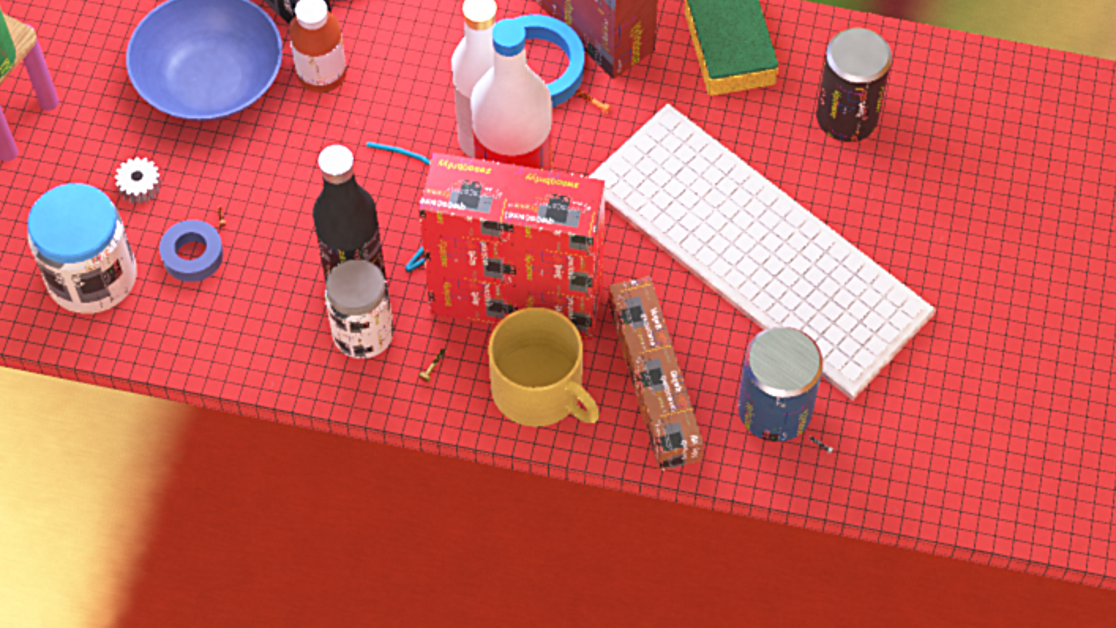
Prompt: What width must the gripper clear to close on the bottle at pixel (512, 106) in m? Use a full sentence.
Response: The span of the bottle at pixel (512, 106) from edge to edge is 0.07m.

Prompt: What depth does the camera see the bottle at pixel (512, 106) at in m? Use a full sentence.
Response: Relative to the camera, the bottle at pixel (512, 106) sits at a depth of 2.17m.

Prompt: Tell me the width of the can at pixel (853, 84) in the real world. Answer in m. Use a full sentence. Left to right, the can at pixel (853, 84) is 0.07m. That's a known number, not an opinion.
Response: The true width of the can at pixel (853, 84) is 0.07m.

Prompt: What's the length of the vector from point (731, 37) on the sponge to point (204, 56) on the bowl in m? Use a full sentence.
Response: The vector from point (731, 37) on the sponge to point (204, 56) on the bowl has a length of 0.61m.

